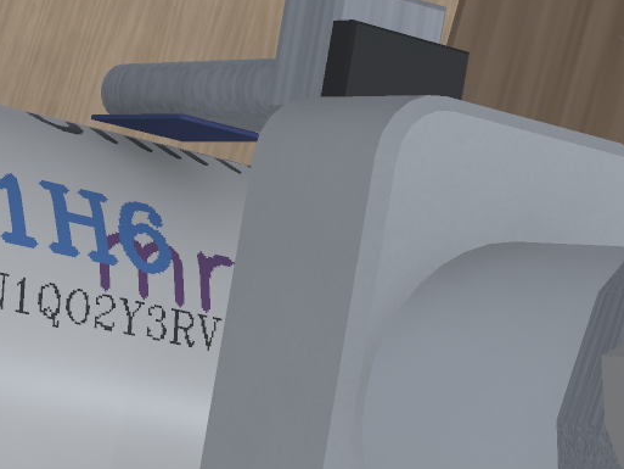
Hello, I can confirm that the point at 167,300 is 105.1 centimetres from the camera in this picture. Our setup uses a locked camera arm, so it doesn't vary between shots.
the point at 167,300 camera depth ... 105.1 centimetres
